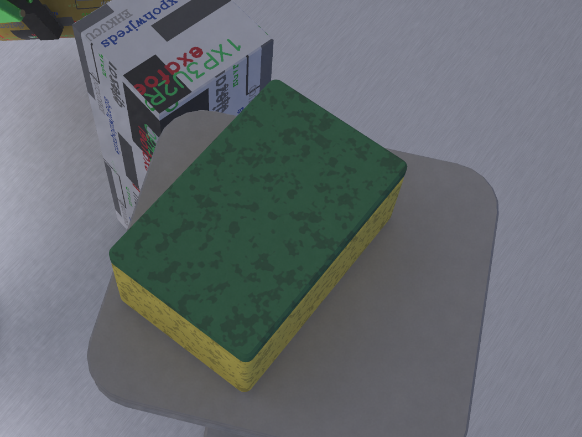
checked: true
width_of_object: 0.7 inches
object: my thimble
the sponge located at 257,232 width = 2.6 inches
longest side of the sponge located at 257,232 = 3.8 inches
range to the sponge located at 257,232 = 12 inches
